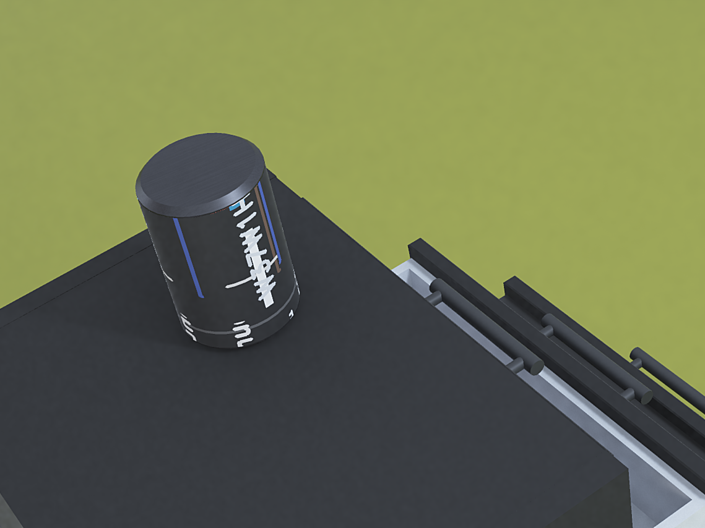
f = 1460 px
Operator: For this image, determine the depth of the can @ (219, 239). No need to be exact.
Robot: 0.8 m.
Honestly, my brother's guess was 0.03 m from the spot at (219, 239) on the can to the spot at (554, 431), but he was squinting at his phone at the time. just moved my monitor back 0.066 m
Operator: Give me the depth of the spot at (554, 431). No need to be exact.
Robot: I'd say 0.77 m.
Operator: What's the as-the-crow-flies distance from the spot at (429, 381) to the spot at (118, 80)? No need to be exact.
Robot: Straight line: 1.26 m.
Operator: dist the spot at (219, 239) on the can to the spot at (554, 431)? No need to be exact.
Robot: 0.21 m
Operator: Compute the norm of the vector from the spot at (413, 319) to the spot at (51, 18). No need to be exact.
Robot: Estimated: 1.42 m.
